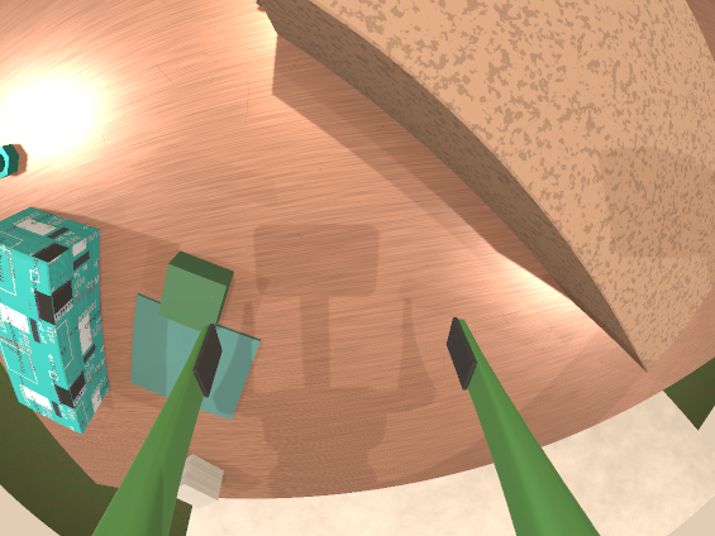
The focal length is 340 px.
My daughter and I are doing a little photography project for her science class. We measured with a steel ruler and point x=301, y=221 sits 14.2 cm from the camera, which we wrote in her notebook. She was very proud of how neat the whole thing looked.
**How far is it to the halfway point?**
7.1 cm

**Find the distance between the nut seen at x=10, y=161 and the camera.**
about 10.2 cm

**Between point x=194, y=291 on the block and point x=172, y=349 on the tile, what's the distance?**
about 5.2 cm

